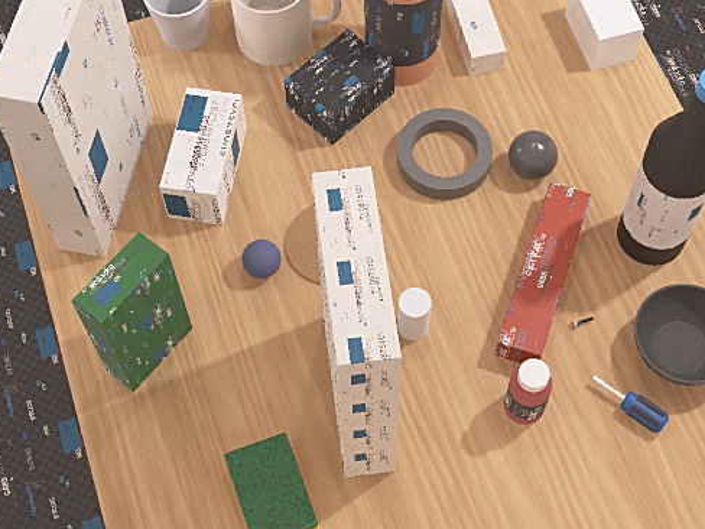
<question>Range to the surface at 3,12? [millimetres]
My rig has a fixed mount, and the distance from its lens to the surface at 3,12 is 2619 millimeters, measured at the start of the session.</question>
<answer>2619 millimeters</answer>
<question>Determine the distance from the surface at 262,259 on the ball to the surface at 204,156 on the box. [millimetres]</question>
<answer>~127 millimeters</answer>
